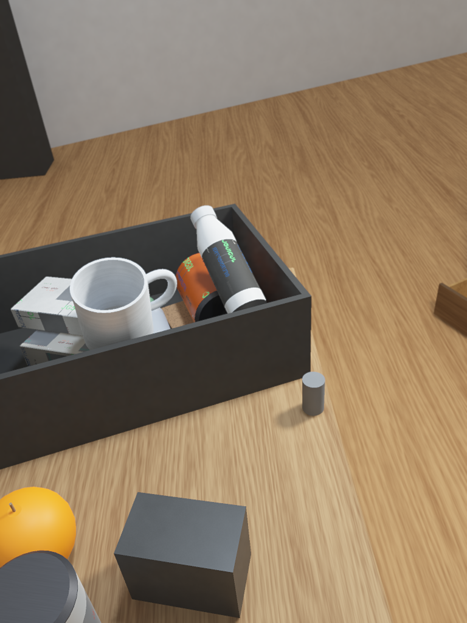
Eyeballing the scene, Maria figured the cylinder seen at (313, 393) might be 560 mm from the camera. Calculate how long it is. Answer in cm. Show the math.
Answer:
Depth: about 59.4 cm
Endpoints: (313, 372), (313, 415)
Size in pixels = 415 - 372 = 43 px
Focal length: about 530 px
Physical size = depth * size in pixels / focal length = 59.4 * 43 / 530 = 4.8 cm
